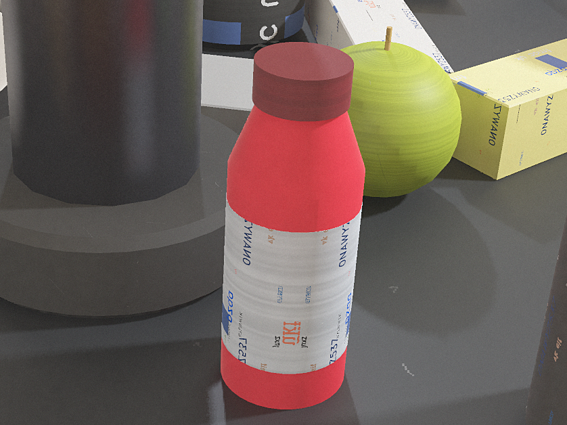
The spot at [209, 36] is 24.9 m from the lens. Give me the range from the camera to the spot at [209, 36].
Roughly 24.9 inches. The 24.9 m figure must have the wrong number or unit.
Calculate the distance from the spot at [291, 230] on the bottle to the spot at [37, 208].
Approximately 4.6 inches.
